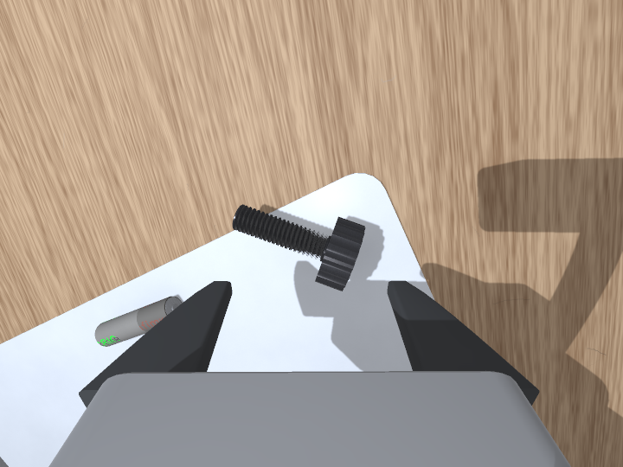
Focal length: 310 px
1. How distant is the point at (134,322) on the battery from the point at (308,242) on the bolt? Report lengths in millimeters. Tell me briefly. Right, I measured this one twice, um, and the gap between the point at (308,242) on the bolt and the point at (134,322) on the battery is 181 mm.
Straight line: 181 mm.
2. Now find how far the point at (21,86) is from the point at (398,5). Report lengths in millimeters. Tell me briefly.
I get 305 mm.
